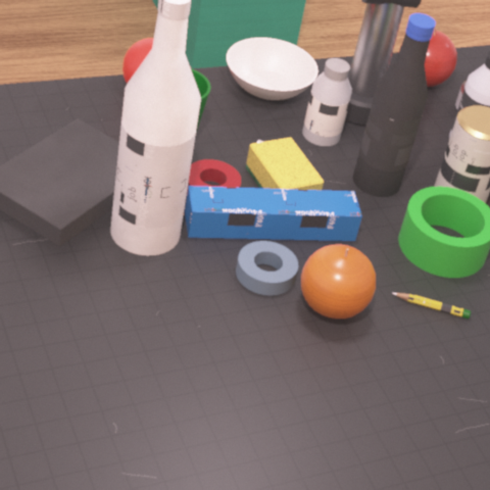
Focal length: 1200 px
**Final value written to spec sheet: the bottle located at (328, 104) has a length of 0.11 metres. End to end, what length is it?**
0.11 metres

